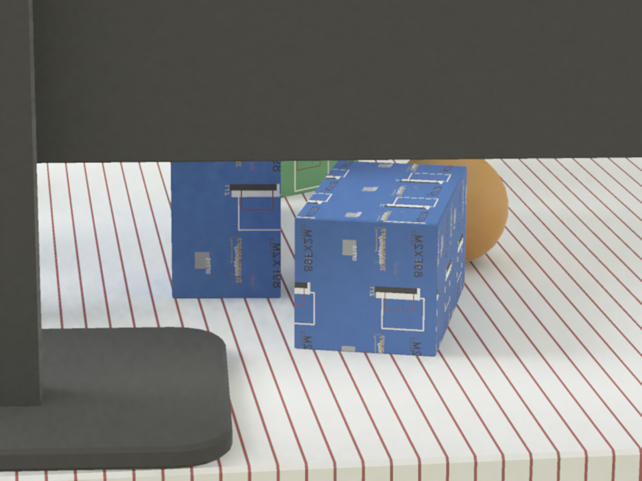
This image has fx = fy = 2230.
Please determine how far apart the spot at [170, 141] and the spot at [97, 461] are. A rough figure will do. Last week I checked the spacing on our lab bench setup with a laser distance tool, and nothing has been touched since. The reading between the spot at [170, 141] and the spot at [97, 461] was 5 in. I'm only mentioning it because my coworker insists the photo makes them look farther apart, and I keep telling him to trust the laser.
5 in
